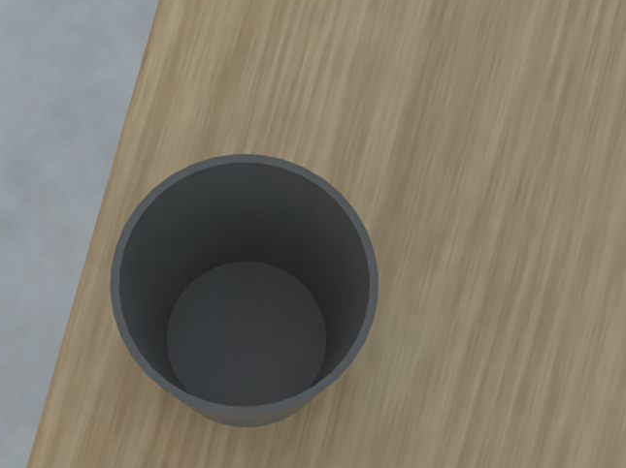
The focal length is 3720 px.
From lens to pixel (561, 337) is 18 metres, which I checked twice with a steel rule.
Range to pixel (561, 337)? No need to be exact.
Roughly 1.4 metres. The 18 metres figure must have the wrong number or unit.
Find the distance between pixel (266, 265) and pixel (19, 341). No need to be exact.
about 0.8 metres
